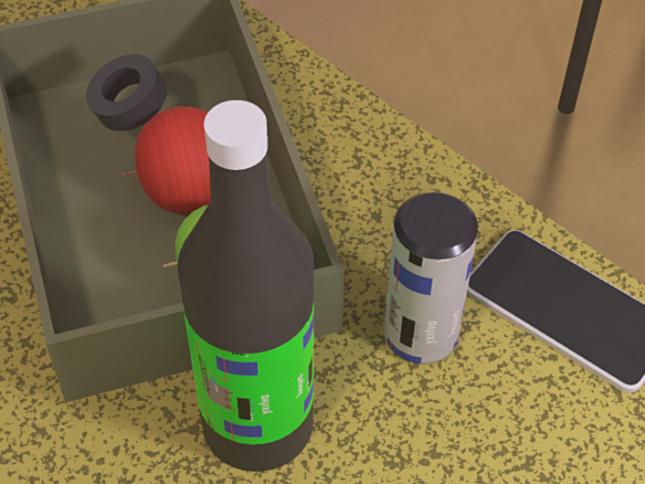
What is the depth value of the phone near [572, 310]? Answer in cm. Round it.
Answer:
Approx. 88 centimeters
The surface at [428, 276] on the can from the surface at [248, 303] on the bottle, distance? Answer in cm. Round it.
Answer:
Approx. 16 centimeters
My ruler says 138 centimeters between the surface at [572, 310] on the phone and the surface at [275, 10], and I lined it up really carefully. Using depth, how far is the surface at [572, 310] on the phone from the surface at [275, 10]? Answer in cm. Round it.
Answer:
138 centimeters
